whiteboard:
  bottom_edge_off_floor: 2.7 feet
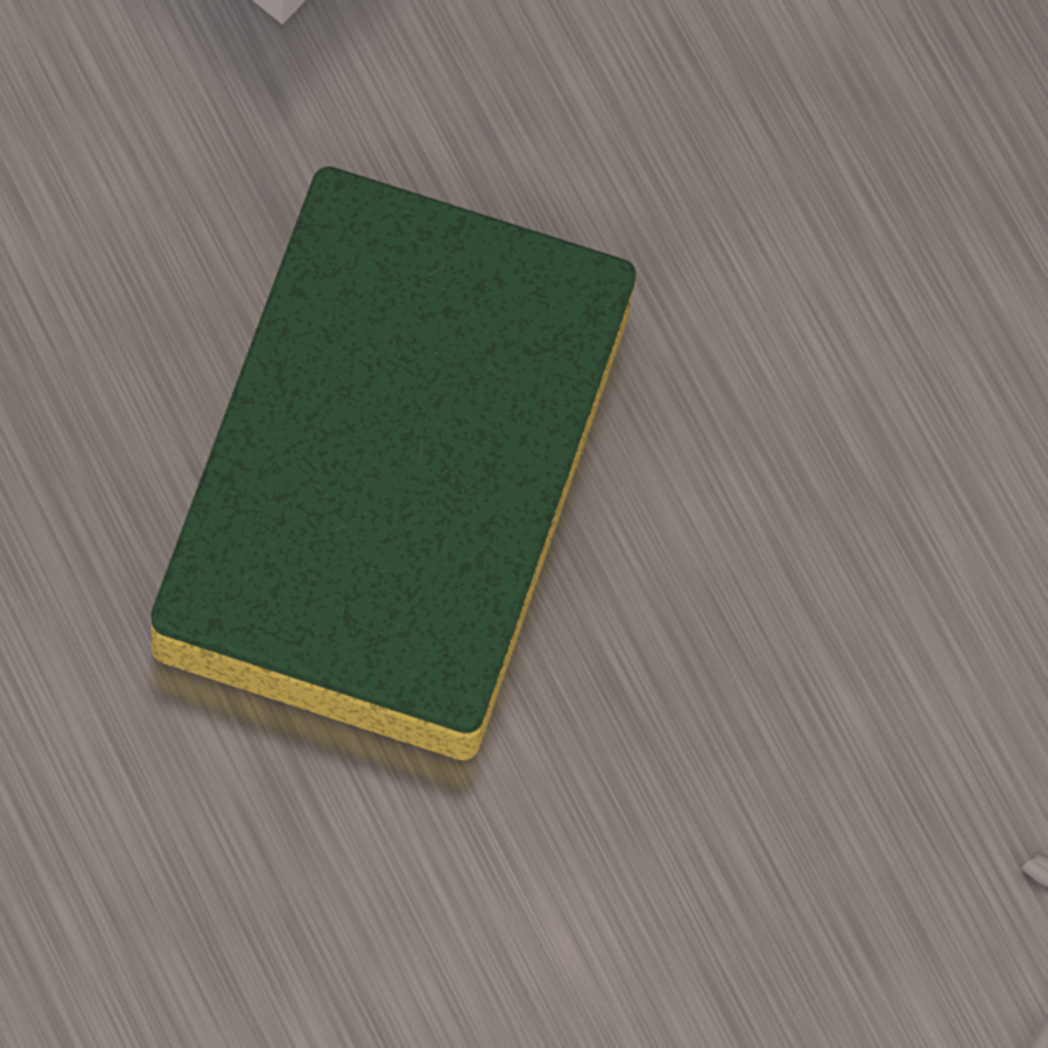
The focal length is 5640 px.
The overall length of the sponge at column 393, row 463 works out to 0.4 feet.
